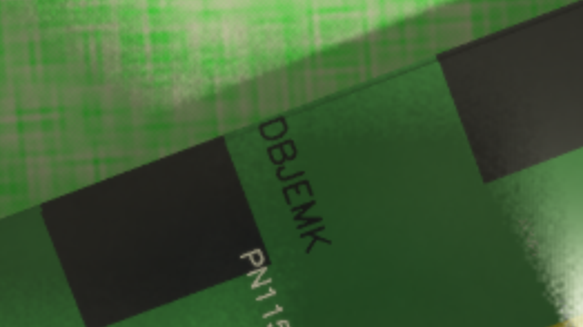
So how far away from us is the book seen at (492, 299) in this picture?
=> ~12.9 centimetres
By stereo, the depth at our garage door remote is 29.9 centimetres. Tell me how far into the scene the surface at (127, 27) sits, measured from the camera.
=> ~15 centimetres
